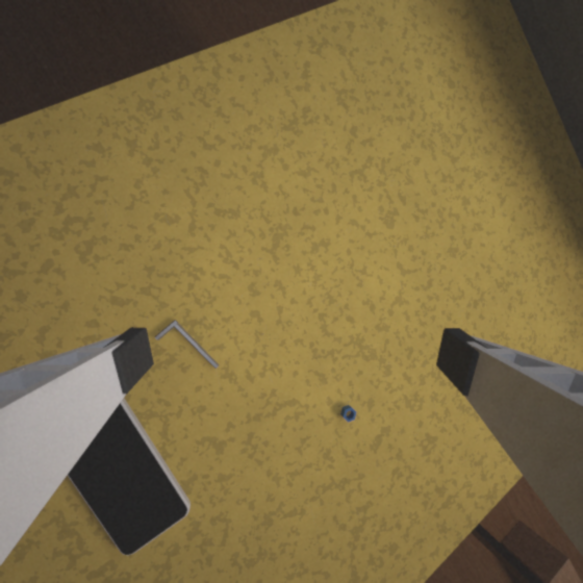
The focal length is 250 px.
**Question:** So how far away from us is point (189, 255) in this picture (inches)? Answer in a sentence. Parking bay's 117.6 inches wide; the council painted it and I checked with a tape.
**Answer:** The distance between the lens and point (189, 255) is 10.8 inches.

